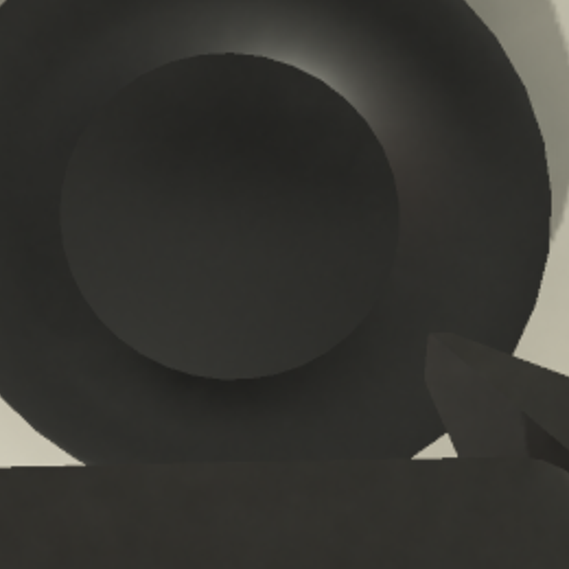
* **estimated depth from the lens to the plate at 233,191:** 24.7 cm
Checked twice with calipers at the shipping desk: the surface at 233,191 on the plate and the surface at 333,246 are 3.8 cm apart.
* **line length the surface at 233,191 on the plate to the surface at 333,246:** 3.8 cm
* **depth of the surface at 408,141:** 24 cm
